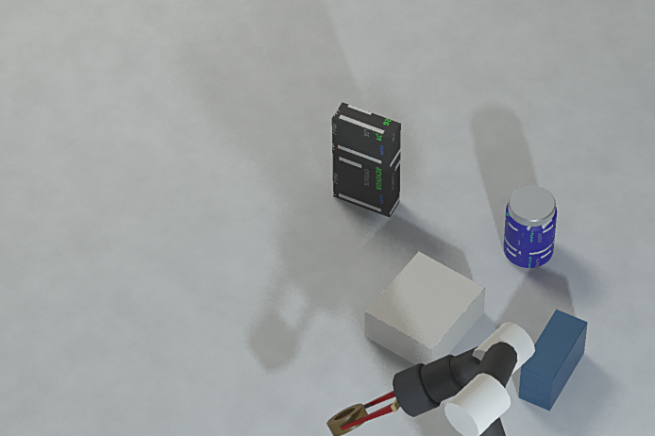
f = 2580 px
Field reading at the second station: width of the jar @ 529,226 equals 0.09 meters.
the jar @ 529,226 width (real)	0.09 meters
